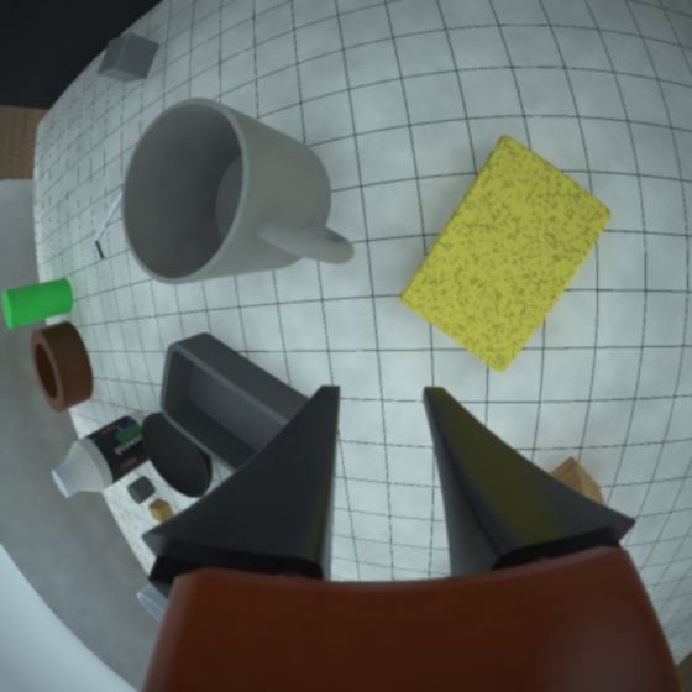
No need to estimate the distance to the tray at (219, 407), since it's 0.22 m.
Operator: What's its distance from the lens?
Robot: Using the given value, 0.22 m.
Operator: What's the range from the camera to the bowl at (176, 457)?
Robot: 0.256 m from the camera.
